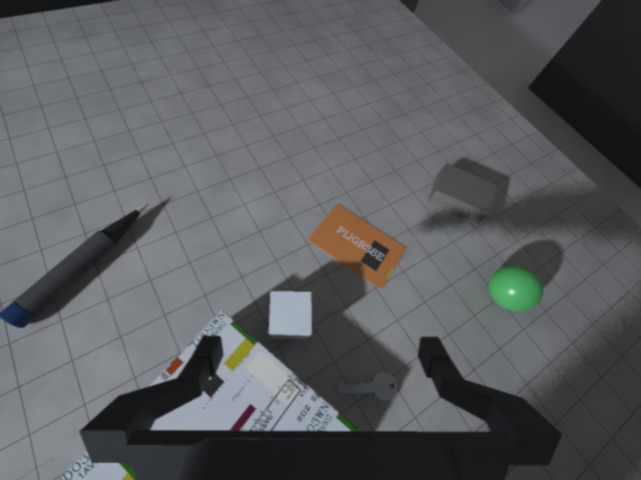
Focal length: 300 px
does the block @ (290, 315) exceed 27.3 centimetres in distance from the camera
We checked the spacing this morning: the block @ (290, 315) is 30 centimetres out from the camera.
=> yes
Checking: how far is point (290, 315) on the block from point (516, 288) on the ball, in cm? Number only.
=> 25.3
